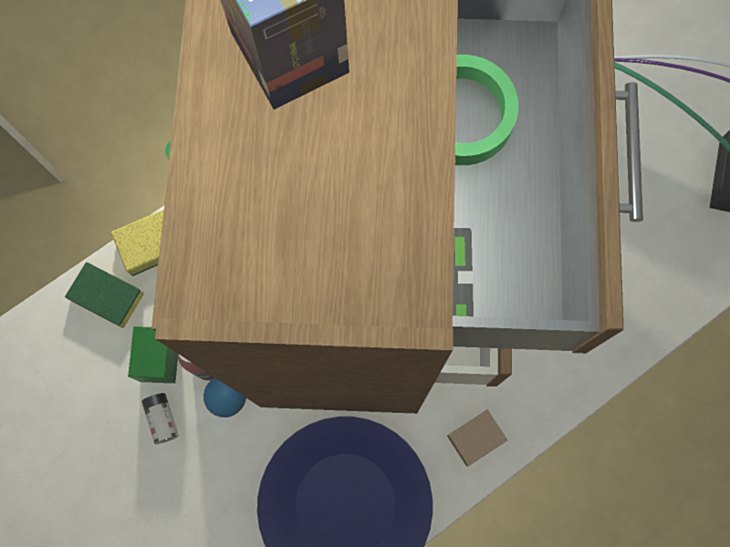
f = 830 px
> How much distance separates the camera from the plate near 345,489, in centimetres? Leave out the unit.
110.3
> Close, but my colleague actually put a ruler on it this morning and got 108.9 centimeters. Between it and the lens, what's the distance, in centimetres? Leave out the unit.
108.9
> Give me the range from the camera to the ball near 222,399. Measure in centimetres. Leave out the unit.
106.9
